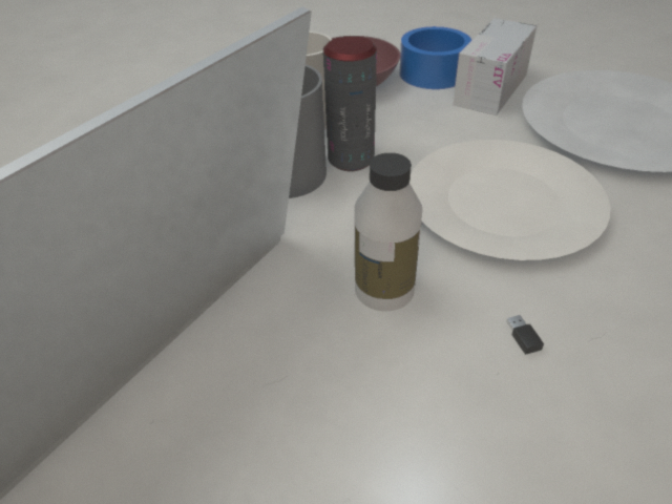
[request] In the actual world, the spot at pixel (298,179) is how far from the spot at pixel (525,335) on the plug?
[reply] I'd say 27.1 cm.
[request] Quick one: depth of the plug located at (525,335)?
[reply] 43.5 cm.
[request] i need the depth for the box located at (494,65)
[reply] Close to 65.9 cm.
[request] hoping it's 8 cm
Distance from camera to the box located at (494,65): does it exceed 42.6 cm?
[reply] yes
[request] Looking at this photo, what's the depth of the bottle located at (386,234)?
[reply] Maybe 41 cm.
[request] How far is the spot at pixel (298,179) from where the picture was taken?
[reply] Looks like 57.2 cm.
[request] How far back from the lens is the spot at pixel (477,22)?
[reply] Maybe 91.7 cm.
